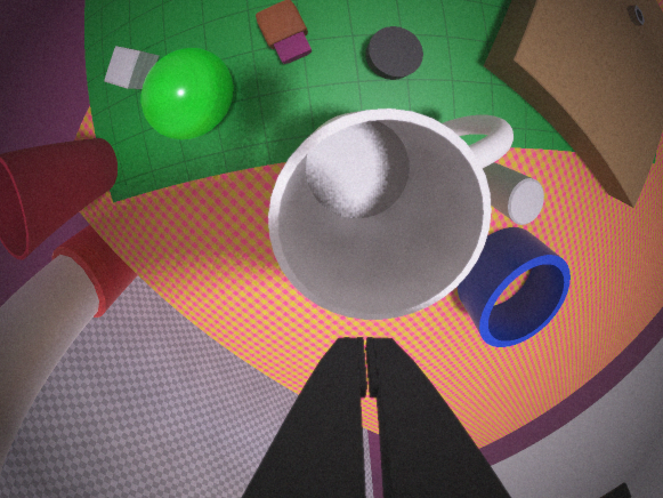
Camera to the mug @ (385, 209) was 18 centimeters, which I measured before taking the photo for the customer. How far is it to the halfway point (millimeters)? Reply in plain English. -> That would be 90 mm.
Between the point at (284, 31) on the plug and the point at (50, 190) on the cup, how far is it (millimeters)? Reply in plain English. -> The point at (50, 190) on the cup and the point at (284, 31) on the plug are 164 mm apart.
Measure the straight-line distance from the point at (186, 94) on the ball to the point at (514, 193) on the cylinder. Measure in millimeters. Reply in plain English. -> As the crow flies, the point at (186, 94) on the ball to the point at (514, 193) on the cylinder is 172 mm.
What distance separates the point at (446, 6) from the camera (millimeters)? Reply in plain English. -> Seen from the camera, the point at (446, 6) lies at a depth of 116 mm.
